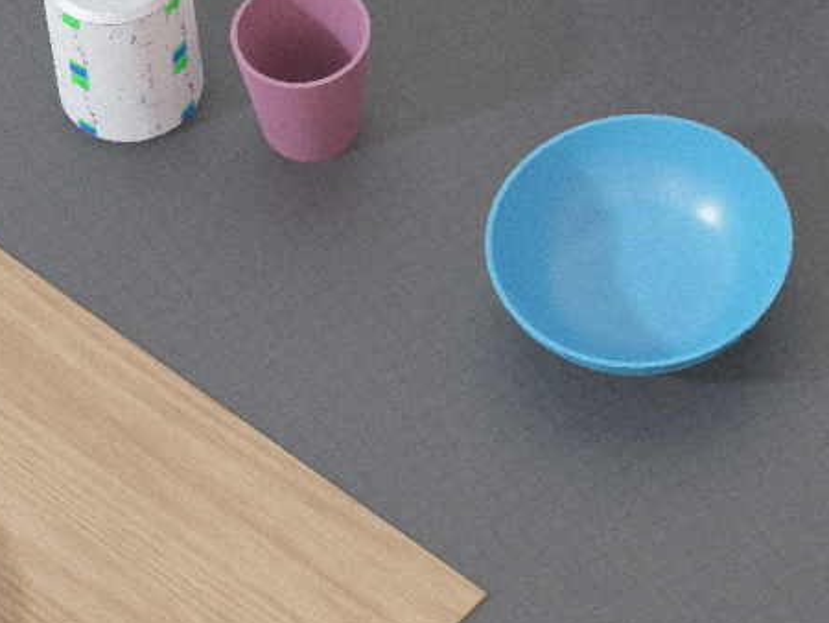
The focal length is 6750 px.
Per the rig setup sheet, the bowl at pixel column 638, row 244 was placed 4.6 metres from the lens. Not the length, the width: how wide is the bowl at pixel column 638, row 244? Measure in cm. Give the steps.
Distance = 460.0 cm (given)
Edges: (485, 245), (791, 245)
Size in pixels = 791 - 485 = 306 px
Actual size = distance * size in pixels / focal length = 460.0 * 306 / 6750 = 20.9 cm
